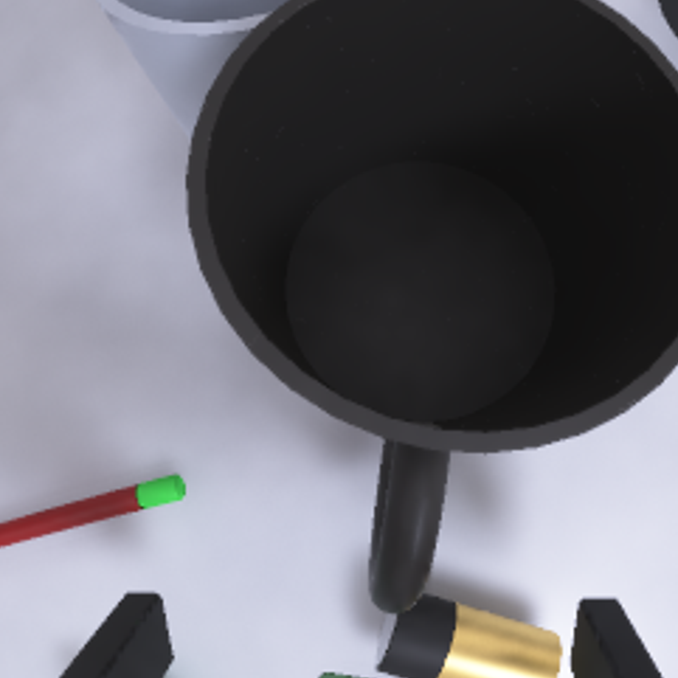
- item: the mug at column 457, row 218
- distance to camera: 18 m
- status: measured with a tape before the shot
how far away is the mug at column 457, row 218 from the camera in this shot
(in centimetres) 18 m can't be right. It looks like about 18.4 cm.
